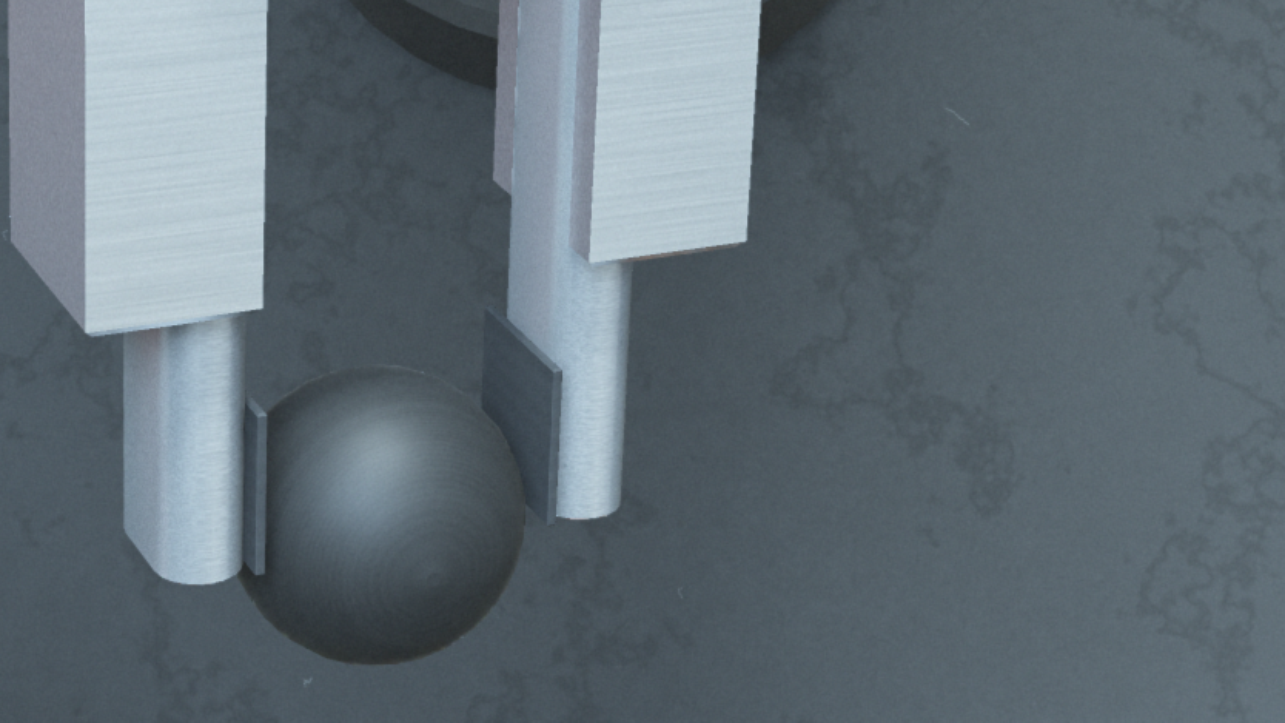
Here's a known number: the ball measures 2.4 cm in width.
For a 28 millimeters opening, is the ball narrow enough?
Yep.
